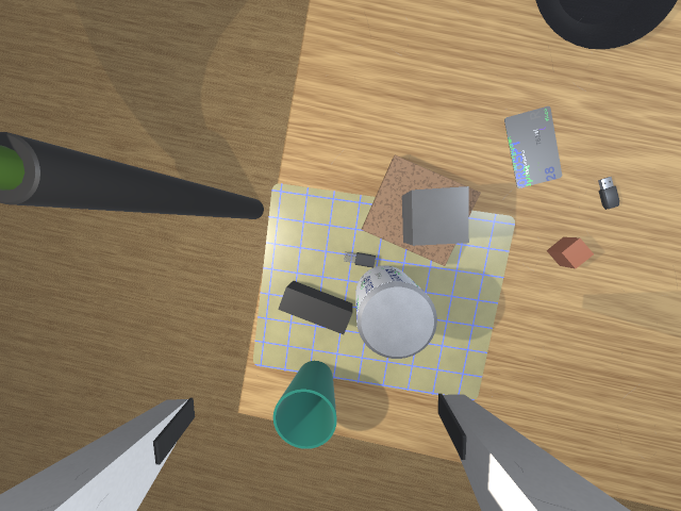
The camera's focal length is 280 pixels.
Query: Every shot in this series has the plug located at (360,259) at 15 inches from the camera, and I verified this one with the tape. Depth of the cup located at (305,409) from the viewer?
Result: 15.1 inches
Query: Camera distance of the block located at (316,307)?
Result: 14.2 inches
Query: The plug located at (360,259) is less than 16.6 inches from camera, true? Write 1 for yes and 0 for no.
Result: 1
